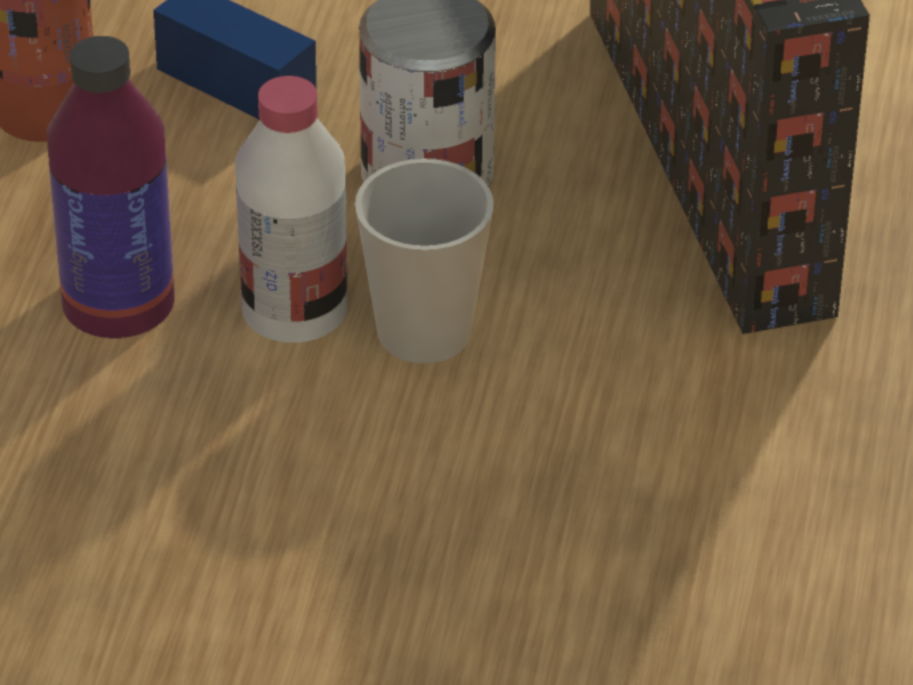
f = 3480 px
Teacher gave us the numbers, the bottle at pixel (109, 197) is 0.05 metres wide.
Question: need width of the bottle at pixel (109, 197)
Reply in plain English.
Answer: I'll go with the given 0.05 metres.

